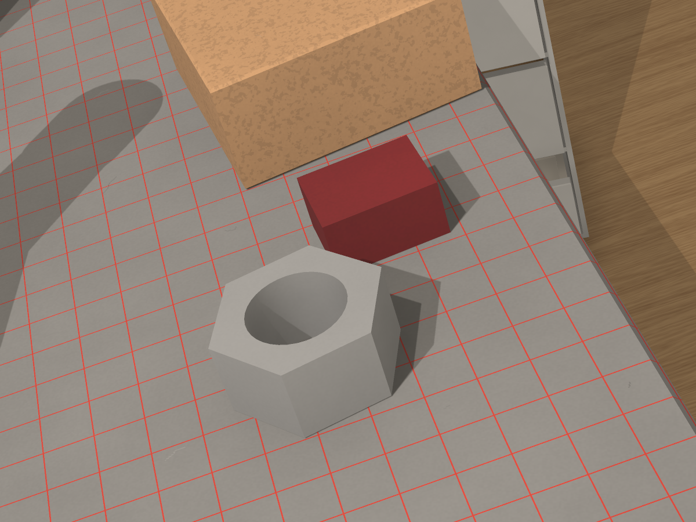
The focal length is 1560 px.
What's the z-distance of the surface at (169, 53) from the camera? About 50.7cm
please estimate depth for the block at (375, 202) About 39cm
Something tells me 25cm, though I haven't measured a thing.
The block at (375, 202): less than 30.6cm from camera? No
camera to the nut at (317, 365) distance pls About 34.6cm
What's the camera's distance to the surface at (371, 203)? About 39cm
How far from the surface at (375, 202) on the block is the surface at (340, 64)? About 5.3cm
